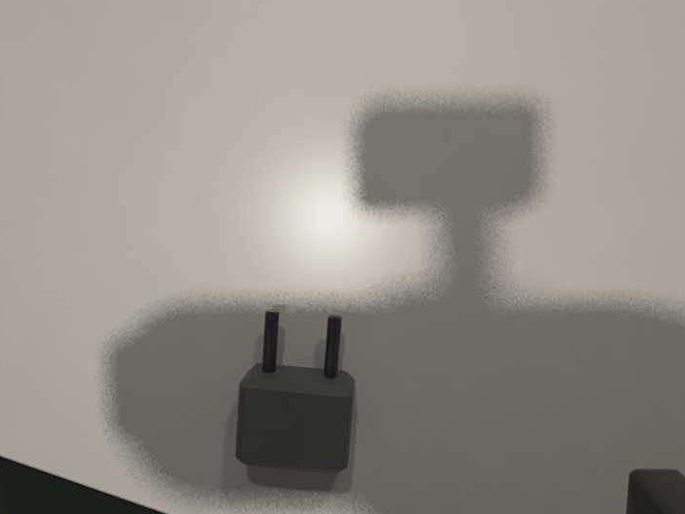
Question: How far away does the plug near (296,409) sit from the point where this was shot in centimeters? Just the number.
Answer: 16.2

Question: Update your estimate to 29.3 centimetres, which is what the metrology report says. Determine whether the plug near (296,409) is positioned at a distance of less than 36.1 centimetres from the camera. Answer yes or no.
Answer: Yes.

